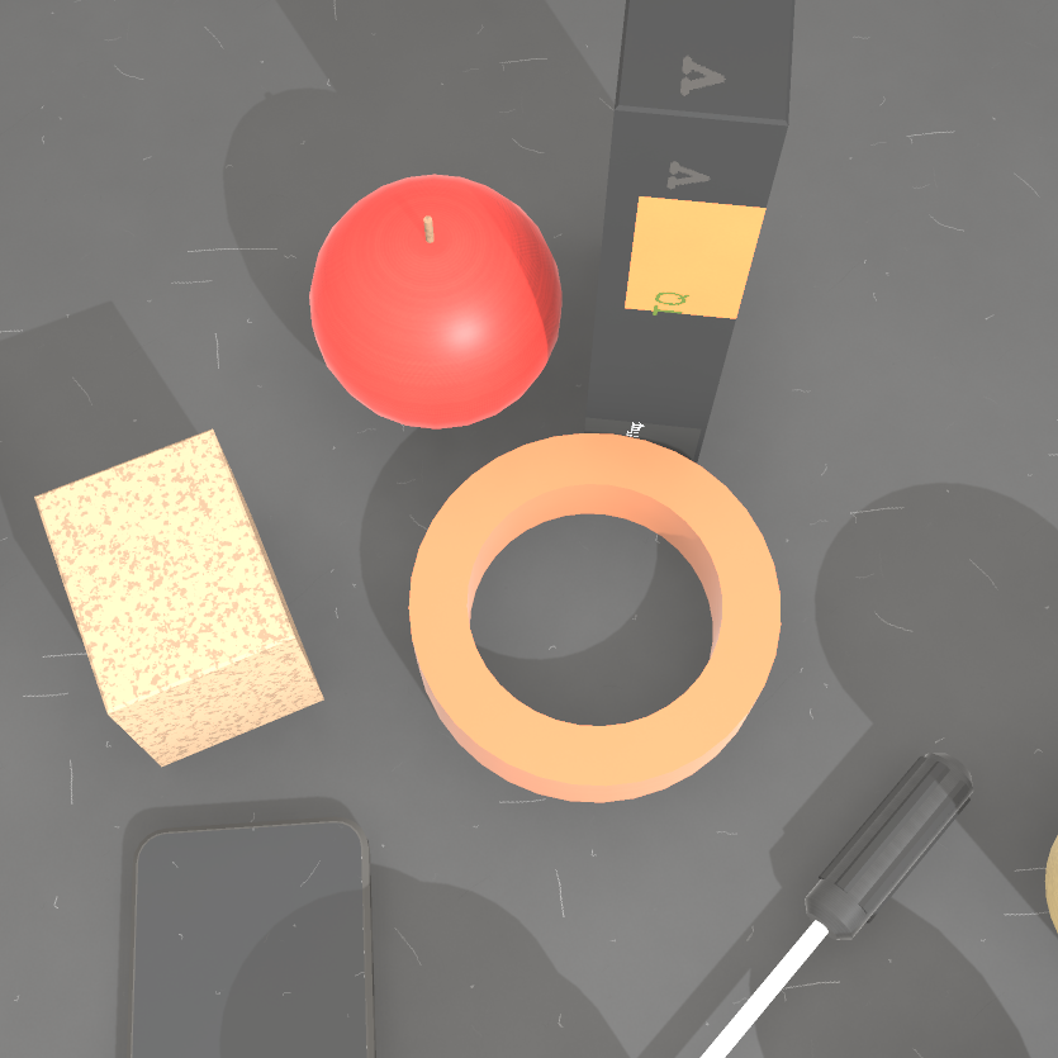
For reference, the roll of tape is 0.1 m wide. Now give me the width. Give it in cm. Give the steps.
Physical span = 10.0 cm (as stated)
There's nothing to calculate: the width is 10.0 cm.
